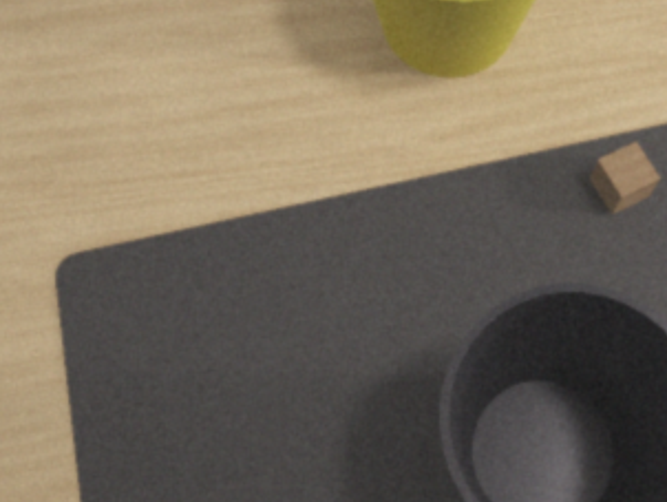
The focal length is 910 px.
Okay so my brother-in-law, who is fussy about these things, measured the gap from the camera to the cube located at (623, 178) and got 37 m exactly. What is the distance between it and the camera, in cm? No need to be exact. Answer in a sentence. It looks closer to 37 centimetres, so I'd double-check that 37 m.
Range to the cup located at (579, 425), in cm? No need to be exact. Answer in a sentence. I'd say 35 centimetres.
